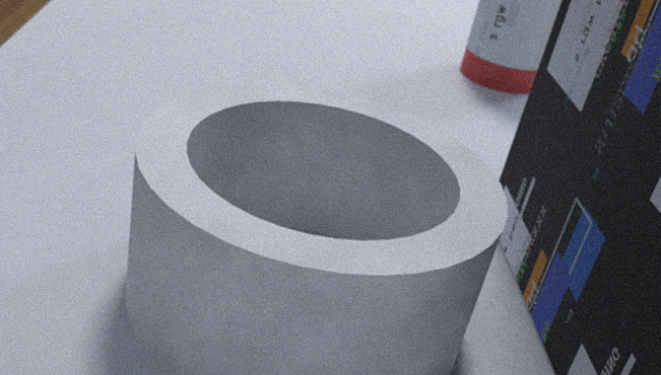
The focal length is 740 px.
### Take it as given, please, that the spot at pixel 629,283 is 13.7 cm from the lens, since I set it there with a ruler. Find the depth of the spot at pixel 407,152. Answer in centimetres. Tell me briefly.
It's 17.2 cm away.

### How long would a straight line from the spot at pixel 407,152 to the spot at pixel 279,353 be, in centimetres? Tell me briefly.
It comes to 6.4 cm.

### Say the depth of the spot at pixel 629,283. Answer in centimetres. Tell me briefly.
13.7 cm.

